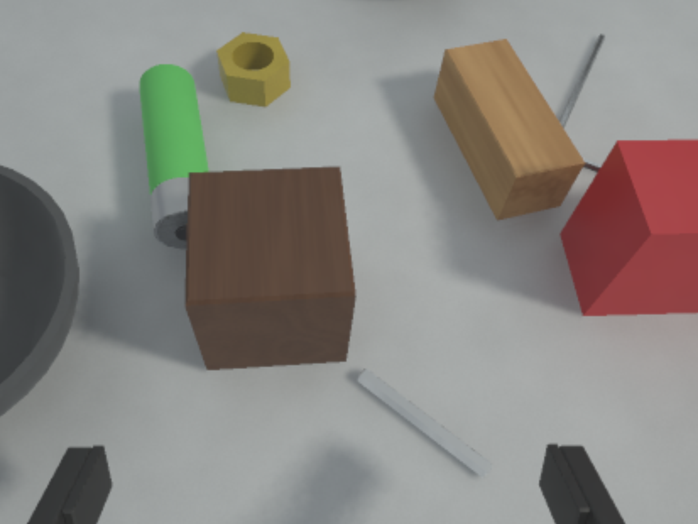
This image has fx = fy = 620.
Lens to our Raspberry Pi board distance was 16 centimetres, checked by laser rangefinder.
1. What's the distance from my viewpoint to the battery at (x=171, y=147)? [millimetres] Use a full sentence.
Seen from the camera, the battery at (x=171, y=147) lies at a depth of 212 millimetres.
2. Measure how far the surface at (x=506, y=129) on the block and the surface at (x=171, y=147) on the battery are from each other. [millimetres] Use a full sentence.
From the surface at (x=506, y=129) on the block to the surface at (x=171, y=147) on the battery it is 115 millimetres.
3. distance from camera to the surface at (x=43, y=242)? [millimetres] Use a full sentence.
The distance from the camera to the surface at (x=43, y=242) is 192 millimetres.
